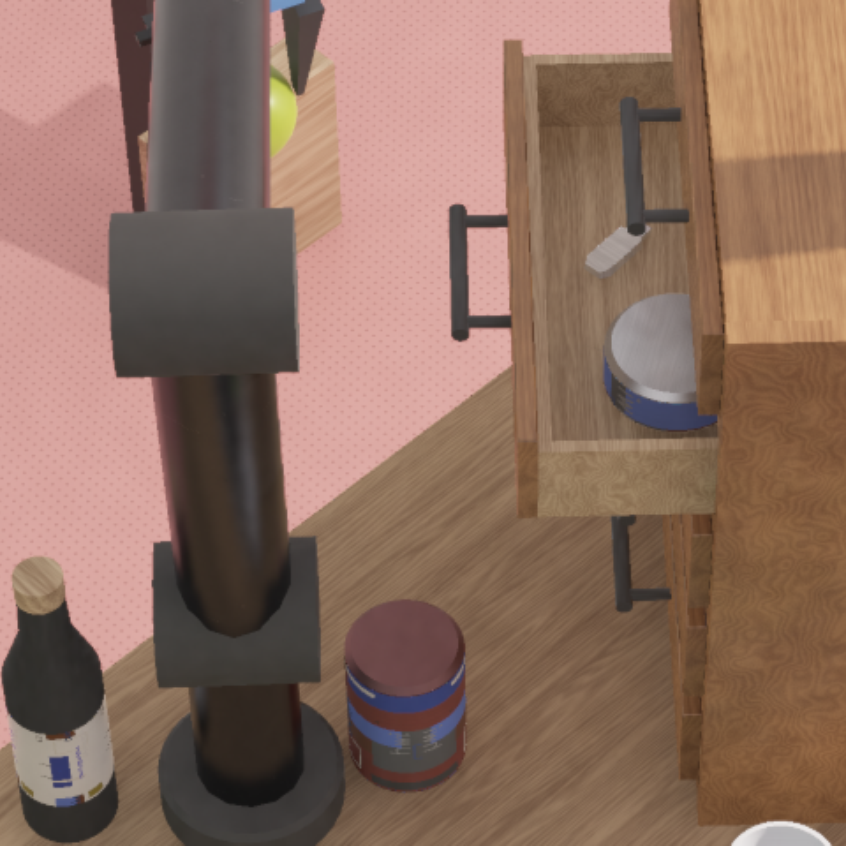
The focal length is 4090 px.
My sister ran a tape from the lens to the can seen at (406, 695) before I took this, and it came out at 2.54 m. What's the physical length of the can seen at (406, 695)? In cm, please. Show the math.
Distance from the camera ≈ 254.0 cm (from the question)
Edge pixels: (403, 600), (407, 792)
Span in the image = √((407 - 403)² + (792 - 600)²) = 192 px
True span = distance from the camera × span in the image / focal length = 254.0 × 192 / 4090 = 11.9 cm
